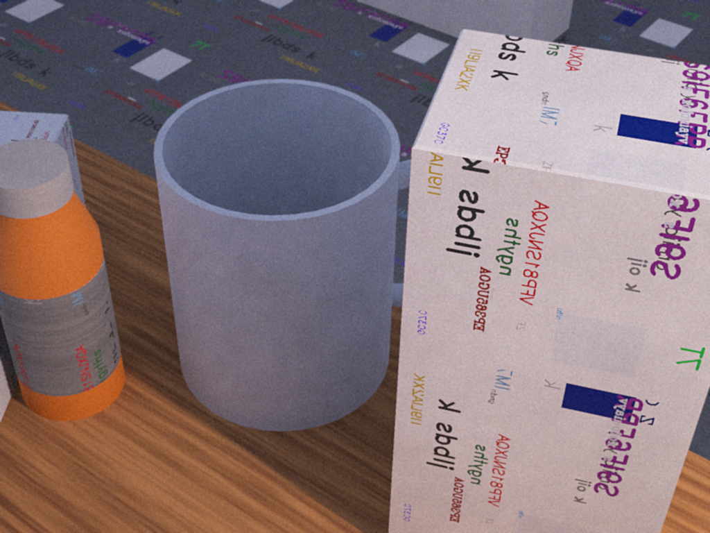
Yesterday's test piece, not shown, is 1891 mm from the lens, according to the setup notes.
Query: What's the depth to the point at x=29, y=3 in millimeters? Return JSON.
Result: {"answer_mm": 2095}
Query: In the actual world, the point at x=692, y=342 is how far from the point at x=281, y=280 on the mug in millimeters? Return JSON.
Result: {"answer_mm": 149}
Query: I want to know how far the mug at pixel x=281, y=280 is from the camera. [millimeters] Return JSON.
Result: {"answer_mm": 389}
